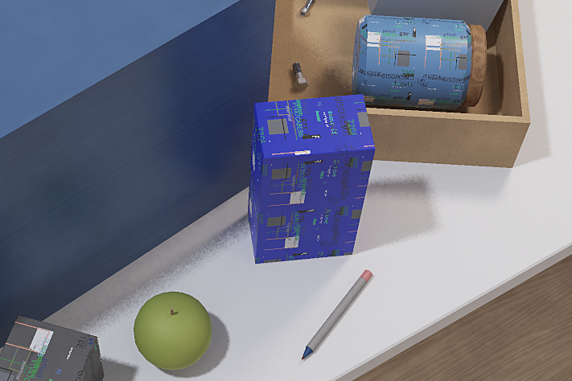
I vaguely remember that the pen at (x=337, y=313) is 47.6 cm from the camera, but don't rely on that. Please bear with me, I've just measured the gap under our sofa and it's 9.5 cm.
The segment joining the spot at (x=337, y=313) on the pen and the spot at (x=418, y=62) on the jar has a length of 25.7 cm.
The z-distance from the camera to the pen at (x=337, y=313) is 103.9 cm.
